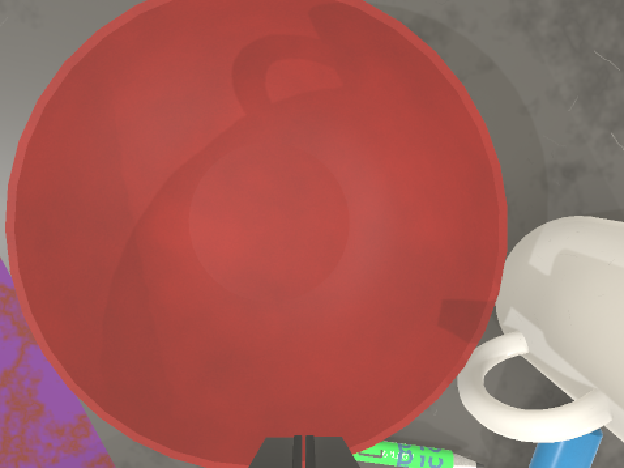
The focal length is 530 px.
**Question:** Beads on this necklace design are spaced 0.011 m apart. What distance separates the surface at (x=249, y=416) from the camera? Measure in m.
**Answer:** 0.214 m.

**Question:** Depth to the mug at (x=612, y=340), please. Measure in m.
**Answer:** 0.157 m.

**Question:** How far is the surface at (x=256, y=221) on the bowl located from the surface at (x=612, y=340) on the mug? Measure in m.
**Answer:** 0.144 m.

